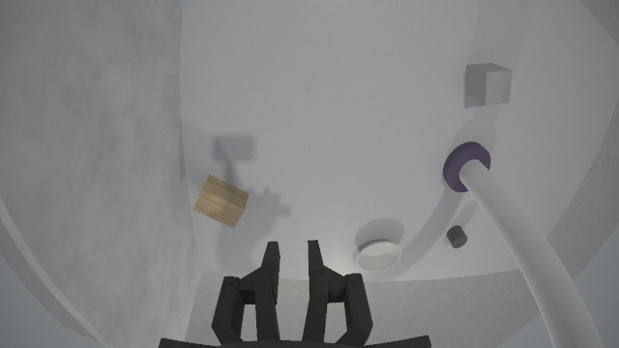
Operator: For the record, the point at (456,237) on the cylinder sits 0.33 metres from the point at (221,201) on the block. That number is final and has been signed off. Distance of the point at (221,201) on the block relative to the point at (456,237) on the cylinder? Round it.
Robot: 0.33 metres
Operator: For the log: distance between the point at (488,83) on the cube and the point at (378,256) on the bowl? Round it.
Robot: 0.29 metres
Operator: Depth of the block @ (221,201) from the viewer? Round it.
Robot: 0.28 metres
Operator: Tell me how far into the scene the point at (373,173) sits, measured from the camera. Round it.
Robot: 0.3 metres
